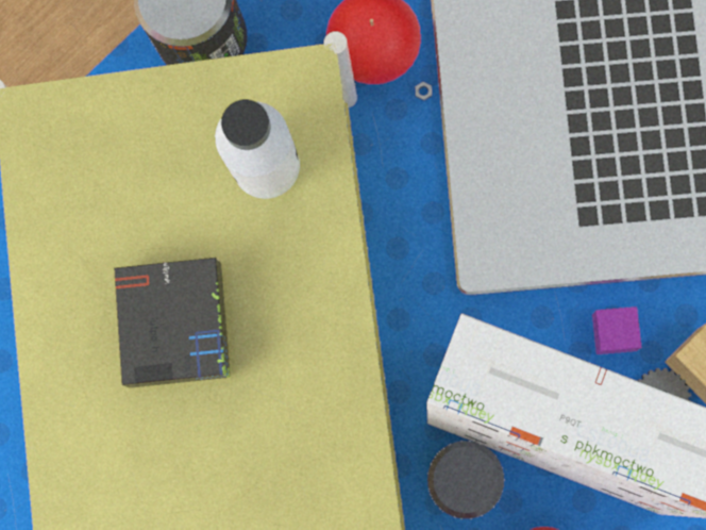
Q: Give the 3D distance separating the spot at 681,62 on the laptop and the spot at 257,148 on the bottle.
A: 423 mm.
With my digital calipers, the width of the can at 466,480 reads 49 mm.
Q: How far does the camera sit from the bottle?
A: 934 mm.
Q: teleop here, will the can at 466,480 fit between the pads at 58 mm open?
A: Yes.
